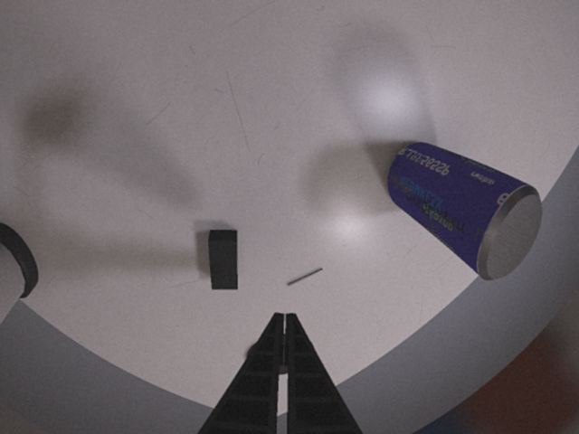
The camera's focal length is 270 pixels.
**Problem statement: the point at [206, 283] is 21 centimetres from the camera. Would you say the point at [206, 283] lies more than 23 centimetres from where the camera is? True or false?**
false

